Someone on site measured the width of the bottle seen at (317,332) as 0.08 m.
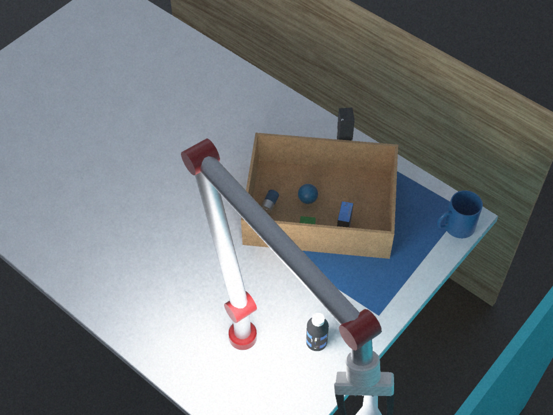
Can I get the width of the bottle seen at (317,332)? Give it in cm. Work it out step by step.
True span ≈ 8.0 cm (as stated)
No estimate is needed, so the answer is 8.0 cm.
